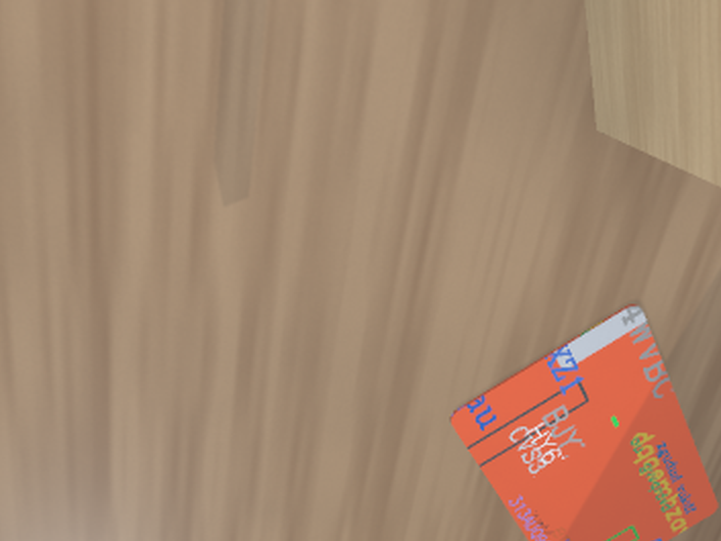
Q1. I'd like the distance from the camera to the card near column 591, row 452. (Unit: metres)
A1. The range from the camera to the card near column 591, row 452 is 0.181 m.

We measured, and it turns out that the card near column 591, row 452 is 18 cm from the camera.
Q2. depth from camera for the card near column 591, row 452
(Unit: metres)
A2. The range from the camera to the card near column 591, row 452 is 0.18 m.

